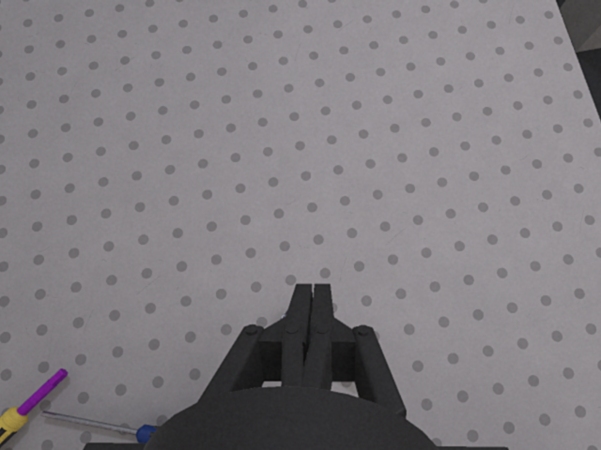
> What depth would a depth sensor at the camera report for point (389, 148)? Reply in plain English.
The camera sees point (389, 148) at a depth of 12.6 inches.
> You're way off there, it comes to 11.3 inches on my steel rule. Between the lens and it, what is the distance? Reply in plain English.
Relative to the camera, point (389, 148) sits at a depth of 11.3 inches.
